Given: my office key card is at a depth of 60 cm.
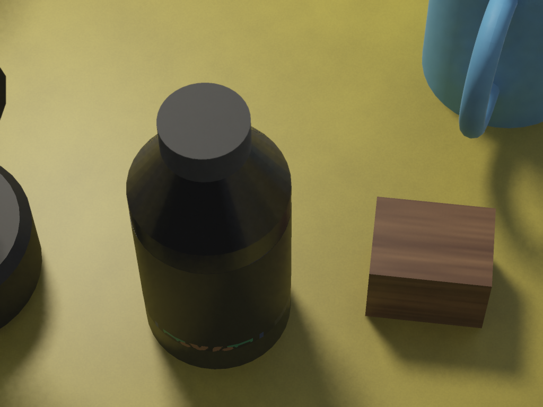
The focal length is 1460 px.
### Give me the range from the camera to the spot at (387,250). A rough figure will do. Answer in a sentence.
Relative to the camera, the spot at (387,250) sits at a depth of 54 cm.

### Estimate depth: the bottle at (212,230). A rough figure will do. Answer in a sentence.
The bottle at (212,230) sits 48 cm from the camera.

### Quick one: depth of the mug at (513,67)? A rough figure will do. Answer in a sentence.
The depth at the mug at (513,67) is 58 cm.

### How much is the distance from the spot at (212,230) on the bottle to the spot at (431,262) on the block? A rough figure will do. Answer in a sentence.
In the real scene, the spot at (212,230) on the bottle and the spot at (431,262) on the block are separated by 10 cm, point to point.

